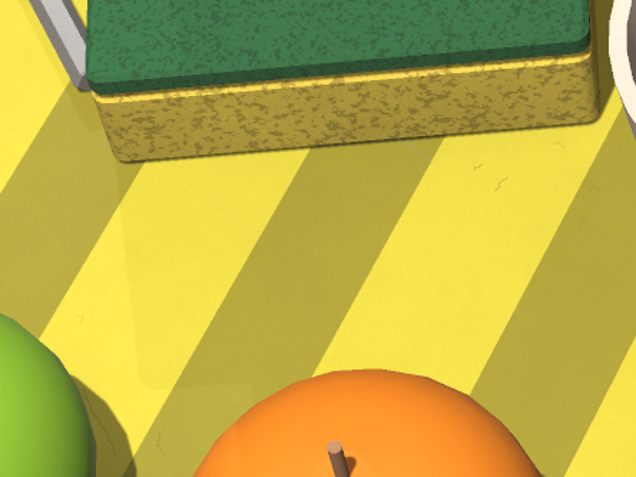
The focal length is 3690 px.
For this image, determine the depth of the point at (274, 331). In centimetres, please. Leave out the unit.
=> 70.5
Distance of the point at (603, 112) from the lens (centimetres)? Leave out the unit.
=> 72.1
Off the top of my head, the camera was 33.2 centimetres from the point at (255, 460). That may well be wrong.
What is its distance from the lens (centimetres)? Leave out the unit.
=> 62.3
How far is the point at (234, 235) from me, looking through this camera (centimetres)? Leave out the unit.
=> 71.8
